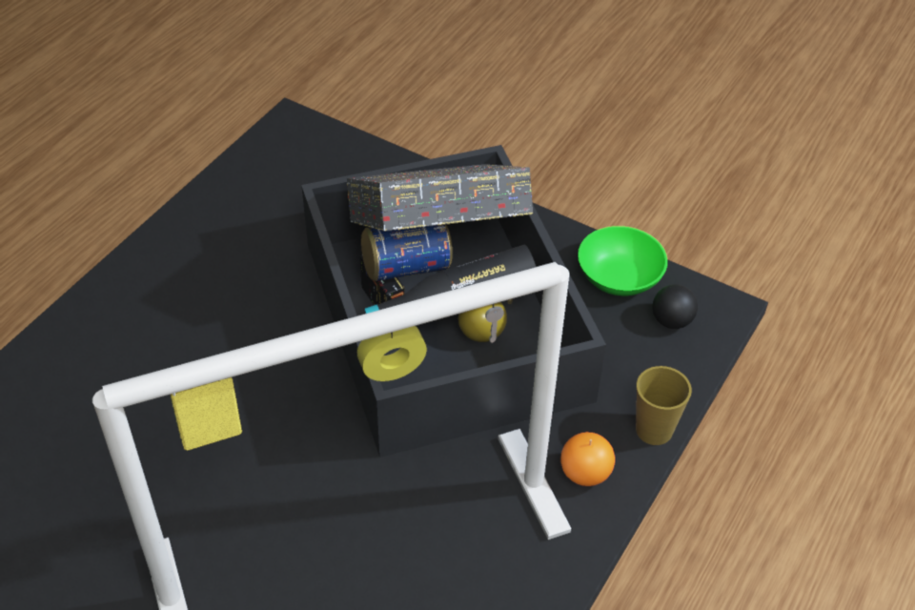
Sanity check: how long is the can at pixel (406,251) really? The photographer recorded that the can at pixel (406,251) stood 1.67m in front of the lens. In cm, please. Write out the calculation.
Depth = 167.0 cm, as given
Opposite edges: (362, 254), (452, 250)
Size in the image = √((452 − 362)² + (254 − 250)²) = 90 px
Focal length ≈ 1230 px
Physical size = depth × size in the image / focal length = 167.0 × 90 / 1230 = 12.2 cm
